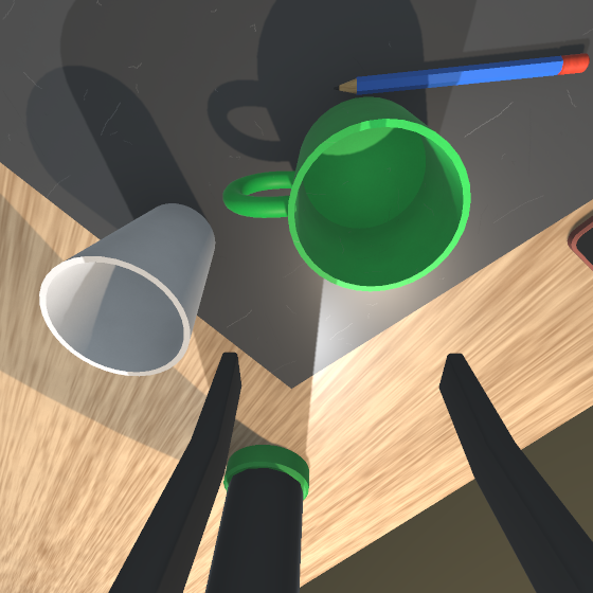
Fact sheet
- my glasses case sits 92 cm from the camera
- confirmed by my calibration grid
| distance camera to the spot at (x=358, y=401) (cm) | 34.8 |
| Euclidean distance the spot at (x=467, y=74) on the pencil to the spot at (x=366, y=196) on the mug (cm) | 7.9 |
